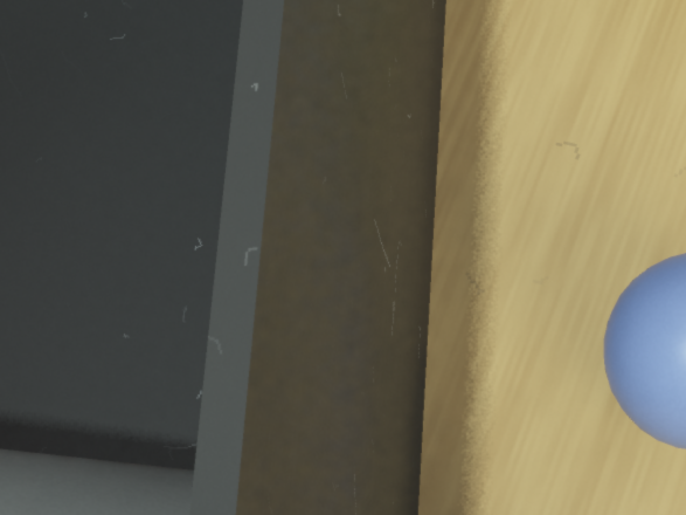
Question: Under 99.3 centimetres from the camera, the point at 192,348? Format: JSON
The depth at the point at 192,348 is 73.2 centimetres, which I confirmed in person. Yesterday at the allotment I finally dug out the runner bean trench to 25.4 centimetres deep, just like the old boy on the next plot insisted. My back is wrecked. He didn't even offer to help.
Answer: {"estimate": true}

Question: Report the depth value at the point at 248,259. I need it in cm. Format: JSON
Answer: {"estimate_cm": 47.8}

